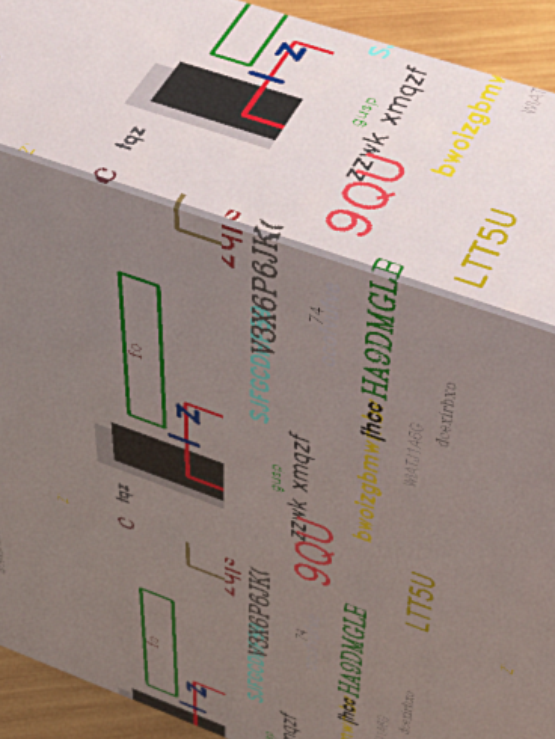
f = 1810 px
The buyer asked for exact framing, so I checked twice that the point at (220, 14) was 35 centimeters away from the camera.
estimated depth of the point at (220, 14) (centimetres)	35
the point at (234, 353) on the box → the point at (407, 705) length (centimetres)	11
